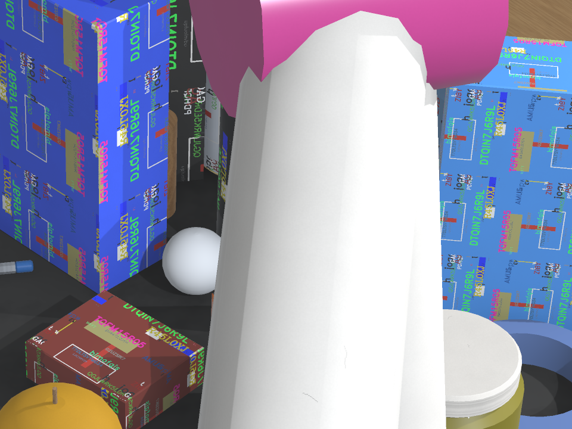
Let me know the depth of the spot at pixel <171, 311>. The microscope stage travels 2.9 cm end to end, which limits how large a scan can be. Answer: About 128.4 cm
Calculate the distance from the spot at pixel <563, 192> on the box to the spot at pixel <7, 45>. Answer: About 34.8 cm
